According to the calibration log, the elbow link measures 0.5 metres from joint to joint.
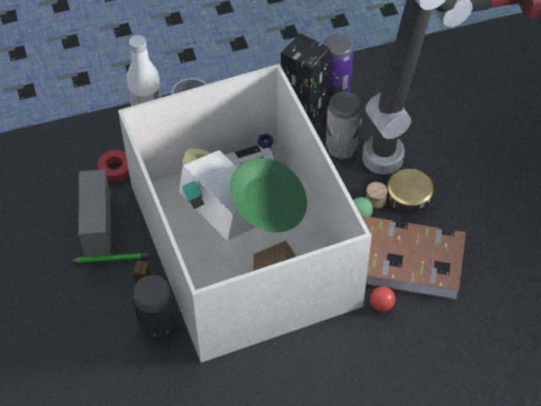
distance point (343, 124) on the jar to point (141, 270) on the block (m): 0.46
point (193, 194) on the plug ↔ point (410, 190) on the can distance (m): 0.42
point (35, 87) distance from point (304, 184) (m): 1.38
